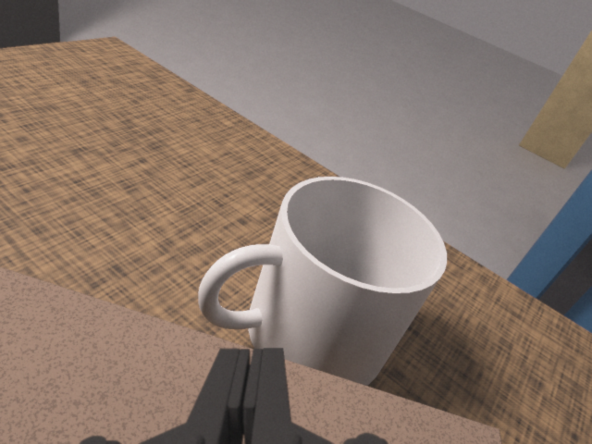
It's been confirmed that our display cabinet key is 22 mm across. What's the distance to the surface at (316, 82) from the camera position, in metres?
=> approximately 2.333 meters
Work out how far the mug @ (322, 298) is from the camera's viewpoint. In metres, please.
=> approximately 0.215 meters
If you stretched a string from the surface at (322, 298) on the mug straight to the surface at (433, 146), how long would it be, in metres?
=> approximately 2.02 meters
